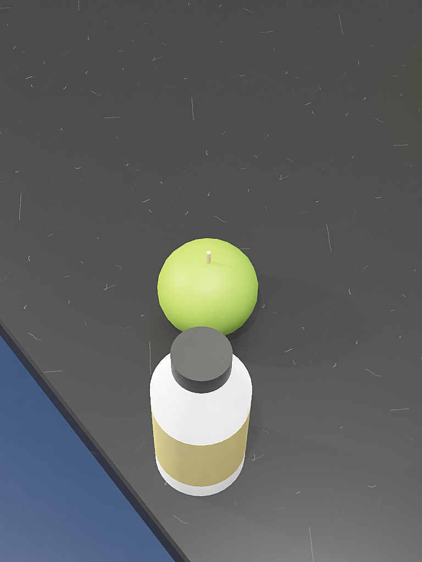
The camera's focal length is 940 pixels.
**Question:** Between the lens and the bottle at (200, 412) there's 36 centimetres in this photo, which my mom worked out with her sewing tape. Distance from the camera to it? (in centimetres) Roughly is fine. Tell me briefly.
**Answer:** From what you told me, 36 centimetres.

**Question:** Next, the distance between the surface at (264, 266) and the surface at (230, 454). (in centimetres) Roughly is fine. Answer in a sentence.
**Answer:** I get 13 centimetres.

